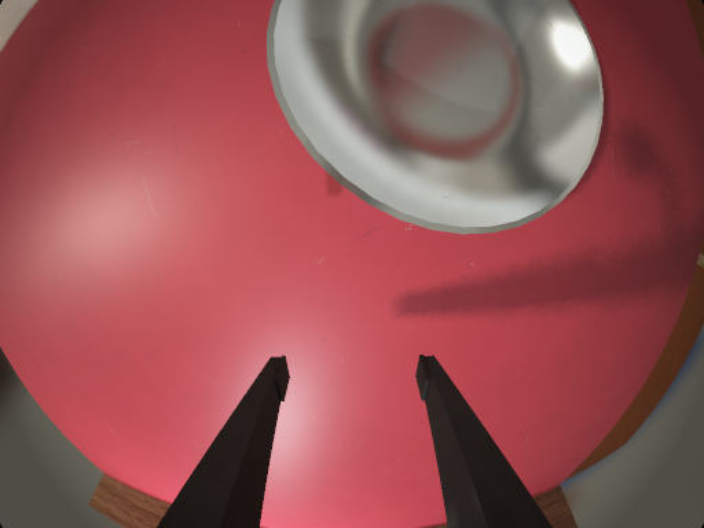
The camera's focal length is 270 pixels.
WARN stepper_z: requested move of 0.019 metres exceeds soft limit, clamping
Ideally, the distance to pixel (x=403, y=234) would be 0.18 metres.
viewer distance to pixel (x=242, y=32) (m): 0.099
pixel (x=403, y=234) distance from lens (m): 0.143
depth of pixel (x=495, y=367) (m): 0.185
